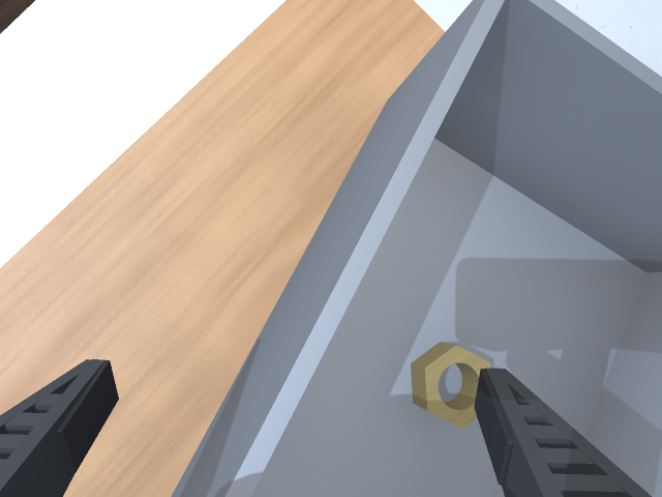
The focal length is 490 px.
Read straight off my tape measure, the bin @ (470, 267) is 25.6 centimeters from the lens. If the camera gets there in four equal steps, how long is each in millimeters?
64 mm.
